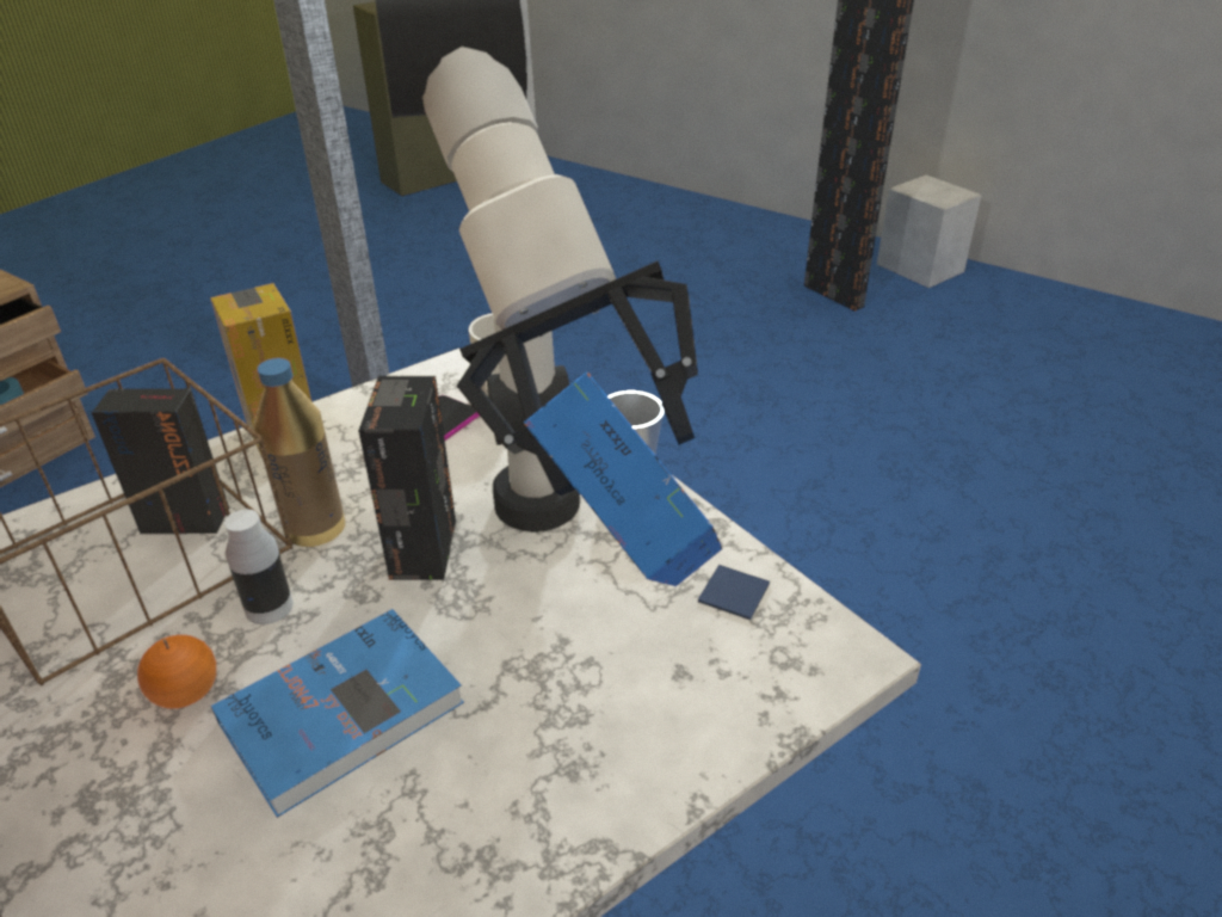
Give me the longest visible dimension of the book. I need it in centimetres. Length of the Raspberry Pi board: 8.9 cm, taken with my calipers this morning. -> around 17.6 cm
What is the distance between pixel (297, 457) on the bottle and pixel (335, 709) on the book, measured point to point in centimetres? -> They're about 26.2 cm apart.
